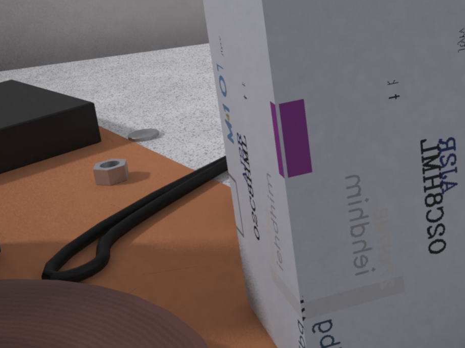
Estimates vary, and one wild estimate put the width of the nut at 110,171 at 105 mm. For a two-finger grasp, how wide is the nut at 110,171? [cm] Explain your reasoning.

Distance from the camera ≈ 43.4 cm
Edges: (94, 175), (127, 168)
Span in the image = √((127 − 94)² + (175 − 168)²) = 34 px
Focal length ≈ 860 px
Actual span = distance from the camera × span in the image ÷ focal length = 43.4 × 34 ÷ 860 = 1.7 cm
